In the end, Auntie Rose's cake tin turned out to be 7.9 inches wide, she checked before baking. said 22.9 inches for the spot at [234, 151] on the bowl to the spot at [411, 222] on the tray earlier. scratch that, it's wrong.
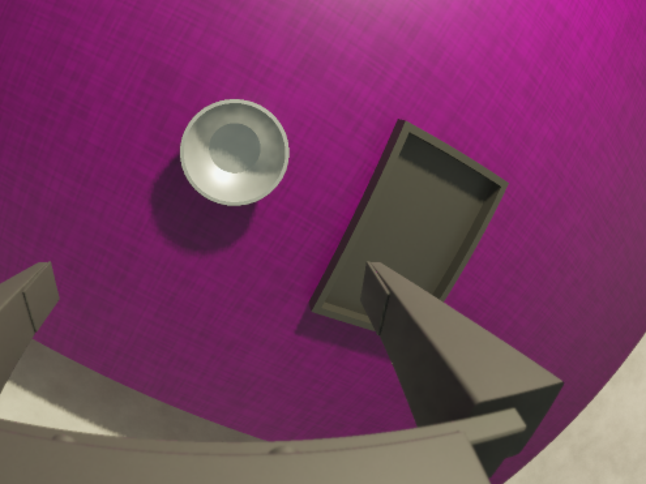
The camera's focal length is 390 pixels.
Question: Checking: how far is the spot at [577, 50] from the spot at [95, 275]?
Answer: About 22.9 inches apart.

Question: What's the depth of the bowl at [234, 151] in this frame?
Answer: Close to 12.3 inches.

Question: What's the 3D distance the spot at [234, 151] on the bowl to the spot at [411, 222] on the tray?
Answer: Somewhere around 7.2 inches.

